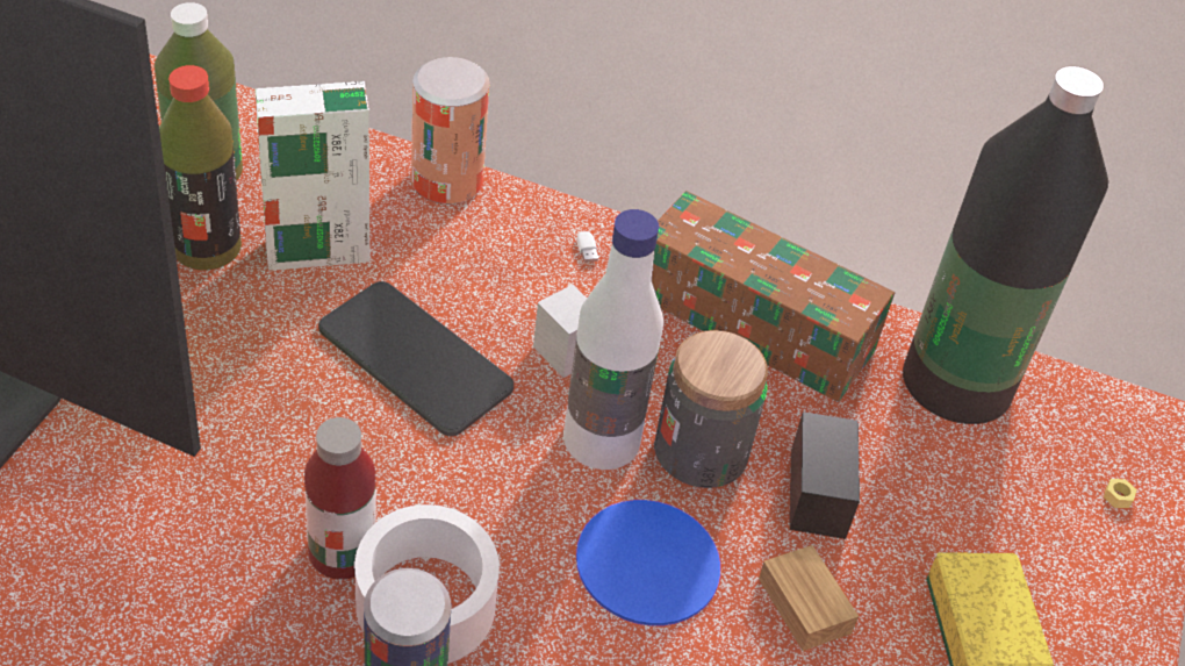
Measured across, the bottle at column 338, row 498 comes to 46 mm.
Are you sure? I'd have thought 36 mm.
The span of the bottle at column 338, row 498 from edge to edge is 46 mm.
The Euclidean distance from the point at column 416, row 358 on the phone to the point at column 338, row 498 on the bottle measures 224 mm.
